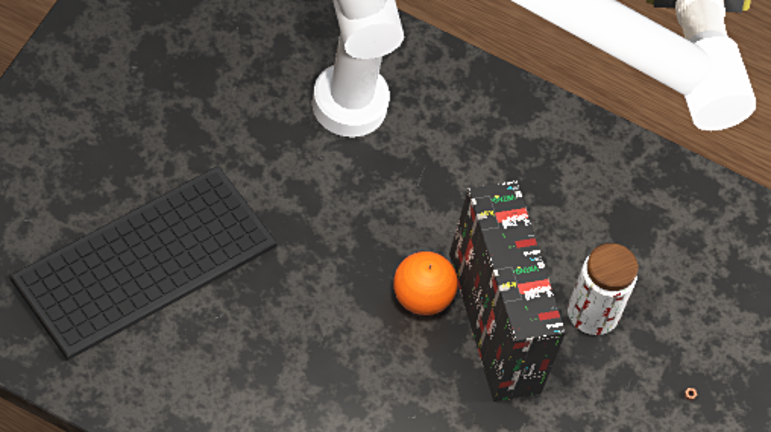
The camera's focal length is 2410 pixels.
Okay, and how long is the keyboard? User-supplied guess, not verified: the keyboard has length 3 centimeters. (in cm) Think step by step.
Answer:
Depth ~ 291.3 cm
Endpoints: (38, 318), (246, 205)
Size in pixels = sqrt((246 - 38)**2 + (318 - 205)**2) = 237 px
True size = depth * size in pixels / focal length = 291.3 * 237 / 2410 = 28.6 cm
